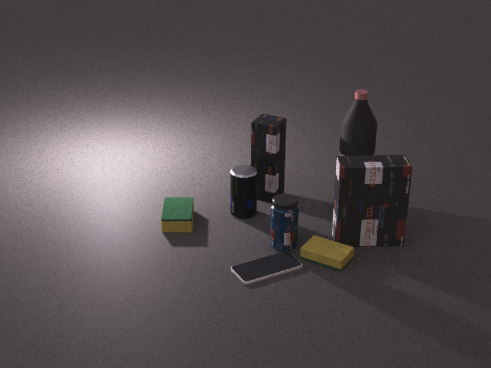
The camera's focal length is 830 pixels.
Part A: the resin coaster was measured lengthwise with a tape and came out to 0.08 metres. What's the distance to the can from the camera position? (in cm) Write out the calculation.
True size ≈ 13.2 cm
Endpoints: (243, 165), (243, 218)
Size in pixels = 218 − 165 = 53 px
Distance from the camera = focal length × true size / size in pixels = 830 × 13.2 / 53 = 206.7 cm
